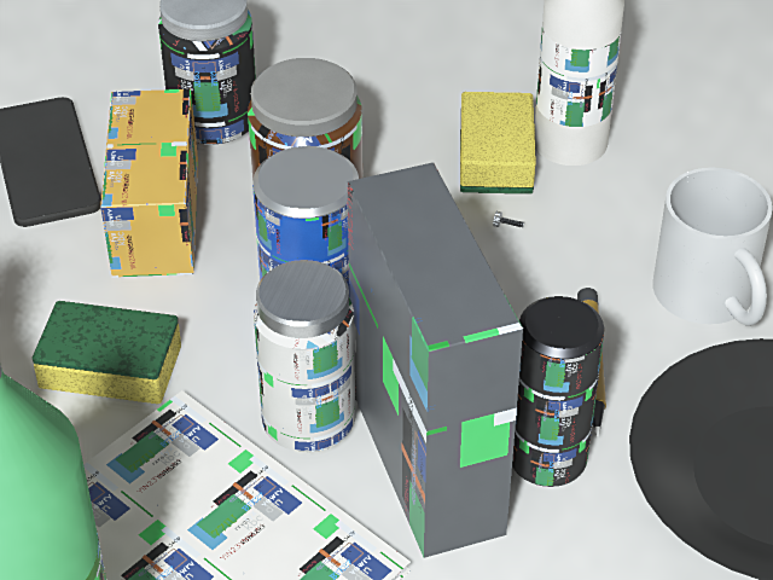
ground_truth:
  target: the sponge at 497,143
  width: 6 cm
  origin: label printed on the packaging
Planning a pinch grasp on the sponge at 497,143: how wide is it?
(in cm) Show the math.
Real span = 6.0 cm (your figure)
No estimate is needed, so the answer is 6.0 cm.
